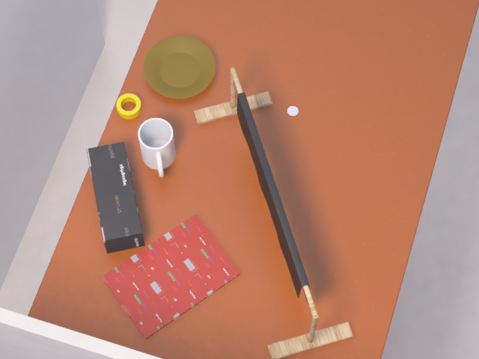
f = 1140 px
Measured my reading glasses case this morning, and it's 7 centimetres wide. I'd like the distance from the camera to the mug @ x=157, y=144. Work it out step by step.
Real size ≈ 6.5 cm
Endpoints: (140, 149), (174, 145)
Size in pixels = √((174 - 140)² + (149 - 145)²) = 34 px
Distance from the camera = focal length · real size / size in pixels = 1140 · 6.5 / 34 = 217.9 cm
